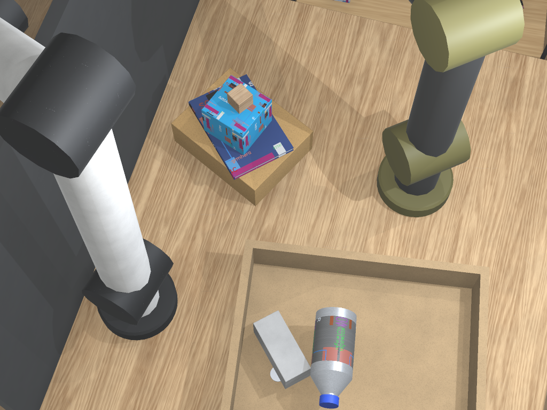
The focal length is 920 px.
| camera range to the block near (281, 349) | 1.45 m |
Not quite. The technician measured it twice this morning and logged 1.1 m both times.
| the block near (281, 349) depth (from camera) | 1.1 m |
